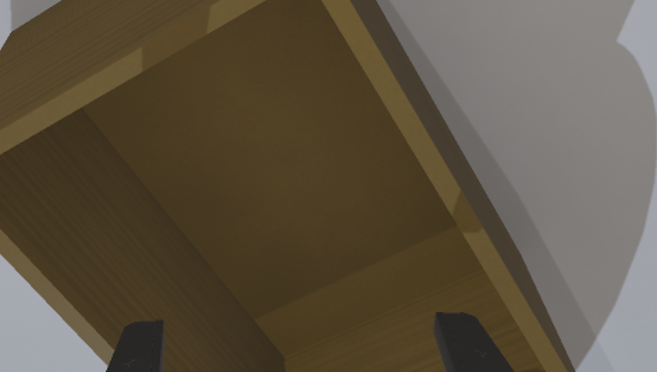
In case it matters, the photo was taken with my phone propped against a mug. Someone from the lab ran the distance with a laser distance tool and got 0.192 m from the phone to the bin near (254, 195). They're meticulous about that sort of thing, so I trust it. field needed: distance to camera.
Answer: The z-distance from the camera to the bin near (254, 195) is 0.192 m.
